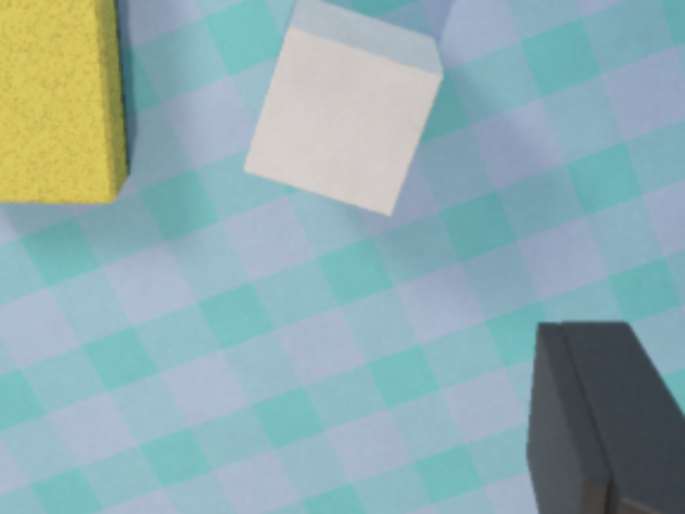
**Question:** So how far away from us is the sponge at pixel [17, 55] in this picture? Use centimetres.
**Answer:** 39.6 cm

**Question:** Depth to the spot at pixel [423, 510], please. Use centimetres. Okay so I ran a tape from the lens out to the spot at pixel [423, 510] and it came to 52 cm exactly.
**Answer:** 52 cm

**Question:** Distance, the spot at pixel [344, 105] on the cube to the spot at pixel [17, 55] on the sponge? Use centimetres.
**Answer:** 12.7 cm

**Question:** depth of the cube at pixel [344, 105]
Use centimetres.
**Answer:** 37.3 cm

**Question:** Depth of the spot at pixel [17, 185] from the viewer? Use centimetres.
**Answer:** 41.9 cm

